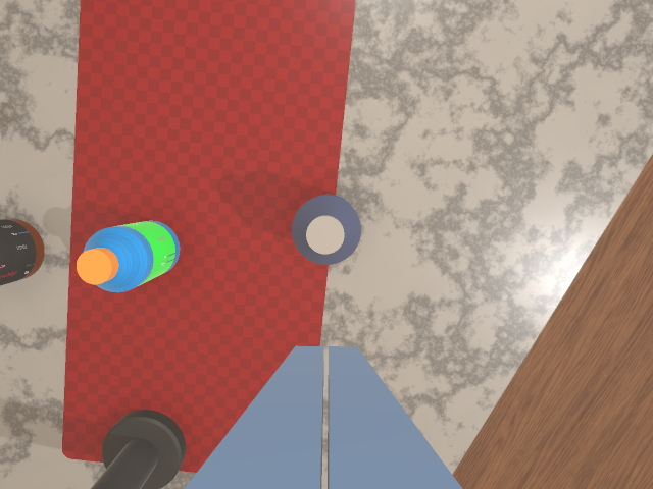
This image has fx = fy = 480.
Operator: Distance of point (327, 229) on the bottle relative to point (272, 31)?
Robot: Around 252 mm.
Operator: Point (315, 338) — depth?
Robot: Around 541 mm.
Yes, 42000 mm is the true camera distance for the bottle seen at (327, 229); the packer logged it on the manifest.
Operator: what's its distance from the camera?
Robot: I think there's been a mix-up: it looks like 379 mm, not 42000 mm.
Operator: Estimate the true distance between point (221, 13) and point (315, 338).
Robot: Around 361 mm.
